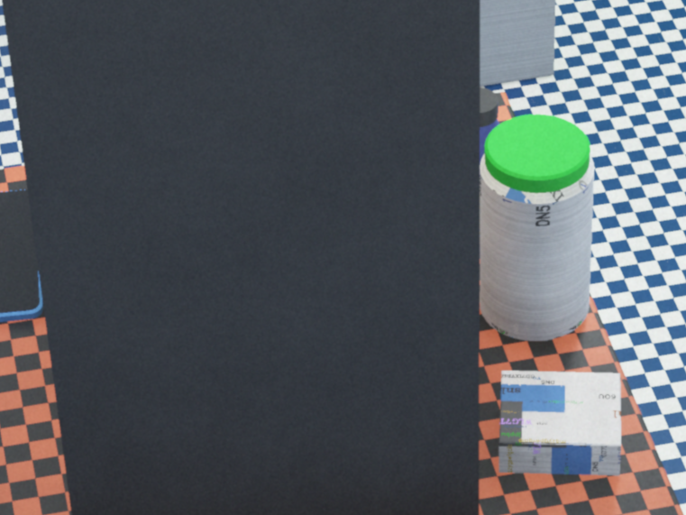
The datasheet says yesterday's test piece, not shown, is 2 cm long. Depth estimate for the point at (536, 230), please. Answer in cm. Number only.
190

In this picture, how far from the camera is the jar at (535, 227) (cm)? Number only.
190

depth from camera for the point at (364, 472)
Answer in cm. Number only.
180

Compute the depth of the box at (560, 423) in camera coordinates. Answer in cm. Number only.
187

